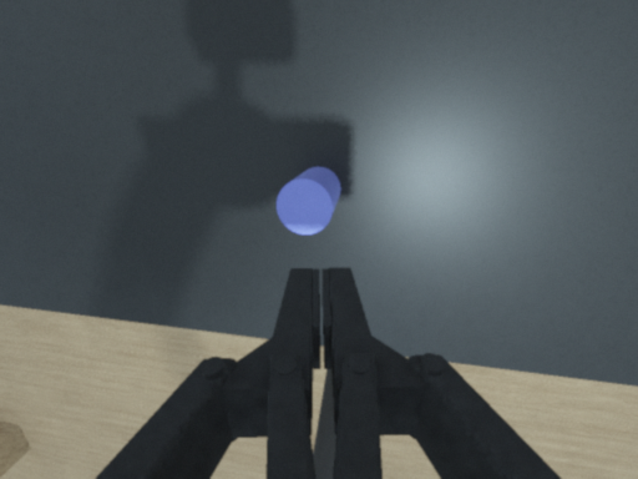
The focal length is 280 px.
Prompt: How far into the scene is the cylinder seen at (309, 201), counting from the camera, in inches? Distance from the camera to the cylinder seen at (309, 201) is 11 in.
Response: The cylinder seen at (309, 201) has a depth from the camera of 11 in.

